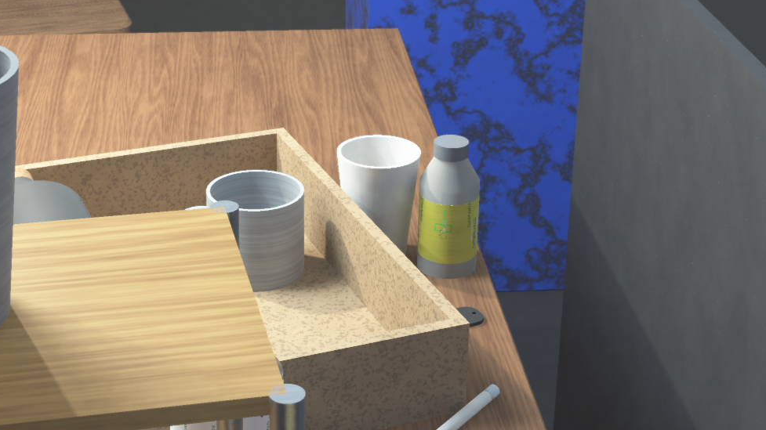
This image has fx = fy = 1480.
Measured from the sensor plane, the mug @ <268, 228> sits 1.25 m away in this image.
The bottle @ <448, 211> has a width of 0.05 m.
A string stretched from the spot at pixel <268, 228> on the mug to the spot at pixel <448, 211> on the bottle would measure 0.16 m.
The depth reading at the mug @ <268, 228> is 1.25 m.
